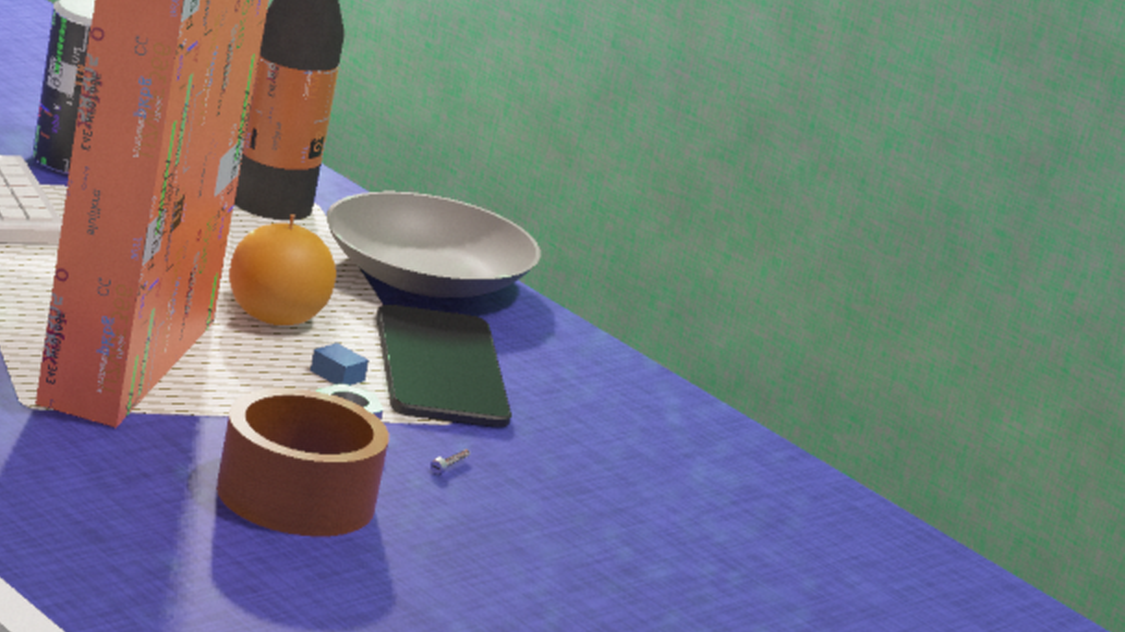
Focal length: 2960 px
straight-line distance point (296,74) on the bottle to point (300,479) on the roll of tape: 49cm
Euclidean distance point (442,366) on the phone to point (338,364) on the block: 8cm
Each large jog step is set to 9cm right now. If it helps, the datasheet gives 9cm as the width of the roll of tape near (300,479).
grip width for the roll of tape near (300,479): 9cm
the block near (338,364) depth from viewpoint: 186cm
